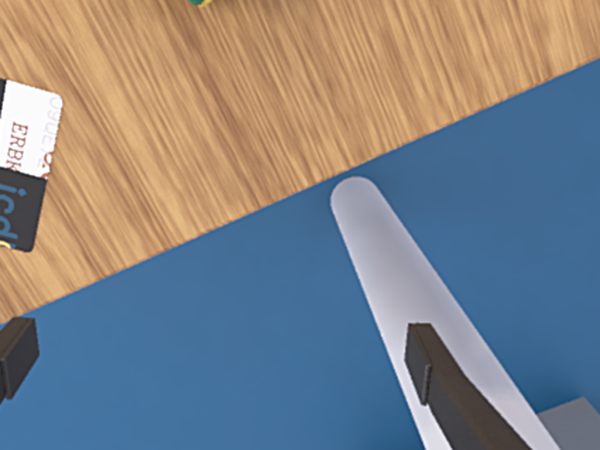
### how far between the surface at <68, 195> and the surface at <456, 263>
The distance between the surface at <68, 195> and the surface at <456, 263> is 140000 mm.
Roughly 922 mm. The 140000 mm figure must have the wrong number or unit.

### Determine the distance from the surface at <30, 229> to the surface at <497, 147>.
899 mm

